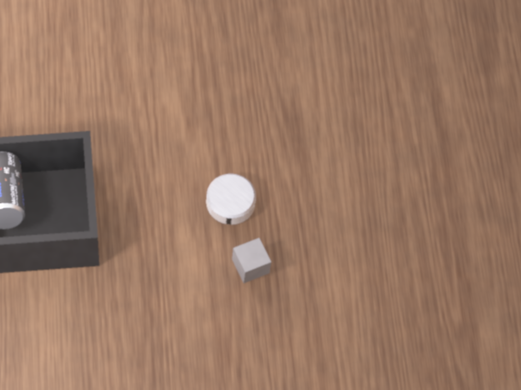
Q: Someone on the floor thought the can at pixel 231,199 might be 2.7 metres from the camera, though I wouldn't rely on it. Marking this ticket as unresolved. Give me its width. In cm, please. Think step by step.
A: Distance ~ 307.6 cm
Edge pixels: (207, 199), (255, 199)
Apparent size = 255 - 207 = 48 px
Focal length ~ 1780 px
Real size = distance * apparent size / focal length = 307.6 * 48 / 1780 = 8.3 cm
